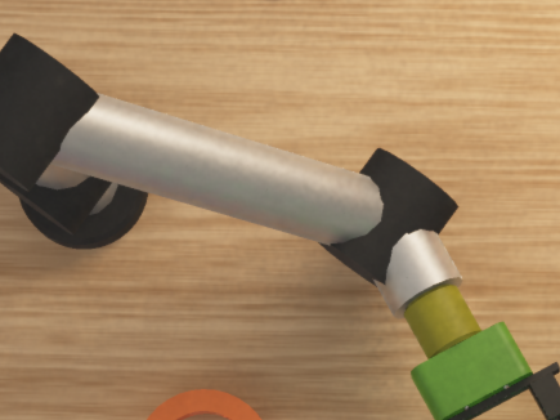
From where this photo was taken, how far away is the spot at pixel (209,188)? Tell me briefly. Its depth is about 2.32 metres.
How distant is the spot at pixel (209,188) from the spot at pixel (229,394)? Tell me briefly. Somewhere around 0.23 metres.
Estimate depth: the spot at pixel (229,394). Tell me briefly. Looks like 2.48 metres.
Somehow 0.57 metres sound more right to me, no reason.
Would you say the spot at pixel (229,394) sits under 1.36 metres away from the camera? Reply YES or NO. NO
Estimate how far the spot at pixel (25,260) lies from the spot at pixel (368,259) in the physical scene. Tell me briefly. Approximately 0.3 metres.
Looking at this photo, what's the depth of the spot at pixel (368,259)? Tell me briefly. 2.39 metres.
